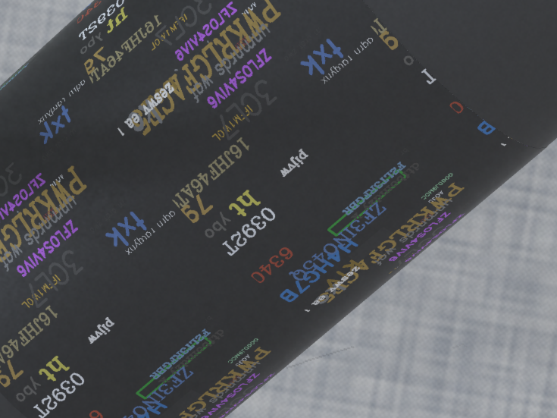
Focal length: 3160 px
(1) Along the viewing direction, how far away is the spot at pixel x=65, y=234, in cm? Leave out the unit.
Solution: 65.8
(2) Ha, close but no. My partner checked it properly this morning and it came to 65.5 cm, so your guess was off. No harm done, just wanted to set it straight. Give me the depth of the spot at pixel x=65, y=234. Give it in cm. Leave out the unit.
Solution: 65.5
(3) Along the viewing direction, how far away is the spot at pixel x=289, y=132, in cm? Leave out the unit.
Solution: 64
